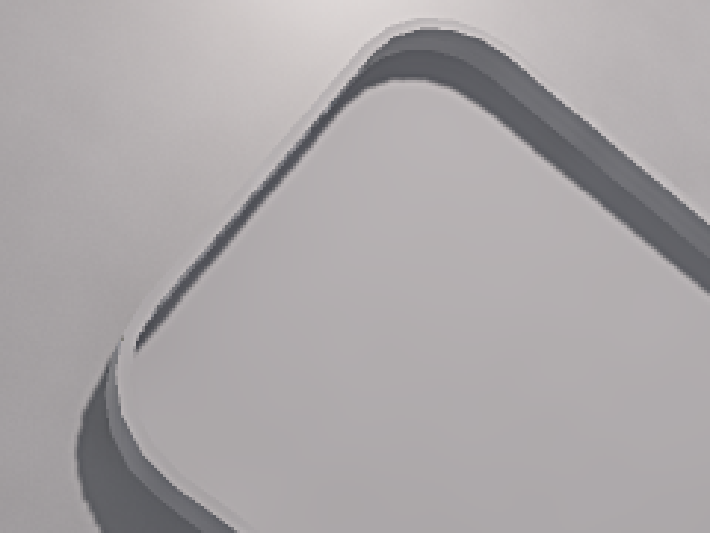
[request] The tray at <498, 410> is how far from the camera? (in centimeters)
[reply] 33.6
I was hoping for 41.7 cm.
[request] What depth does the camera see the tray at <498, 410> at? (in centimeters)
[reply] 33.6
